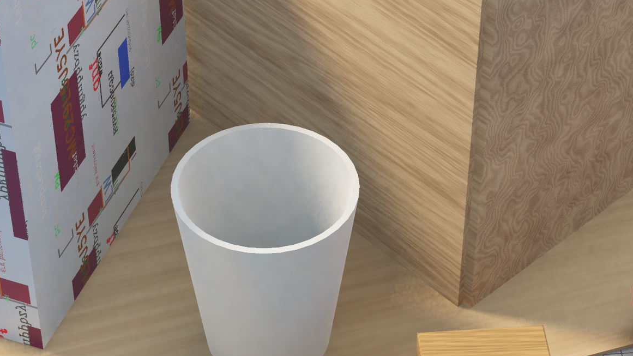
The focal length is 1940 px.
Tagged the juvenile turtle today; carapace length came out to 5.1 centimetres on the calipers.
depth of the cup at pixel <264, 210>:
88.3 centimetres
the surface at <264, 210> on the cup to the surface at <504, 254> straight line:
11.5 centimetres
